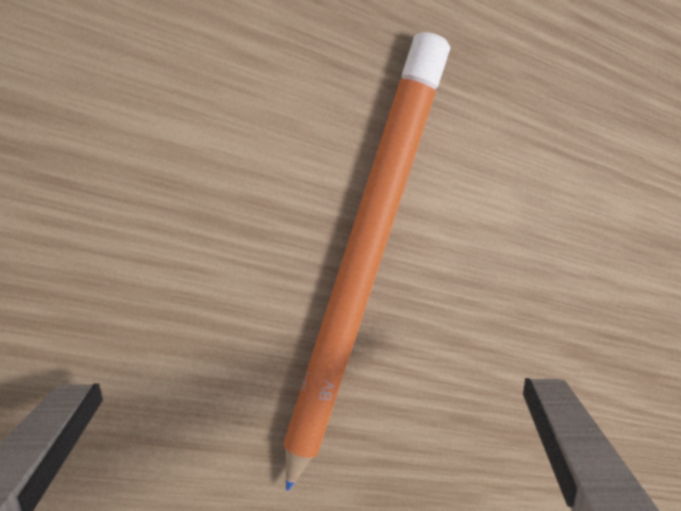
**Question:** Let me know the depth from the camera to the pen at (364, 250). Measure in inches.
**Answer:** Around 5.2 inches.

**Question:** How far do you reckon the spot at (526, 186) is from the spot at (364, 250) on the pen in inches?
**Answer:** Around 2 inches.

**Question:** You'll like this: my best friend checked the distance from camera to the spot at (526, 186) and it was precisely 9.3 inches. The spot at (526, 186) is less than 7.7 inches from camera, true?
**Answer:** Nope.

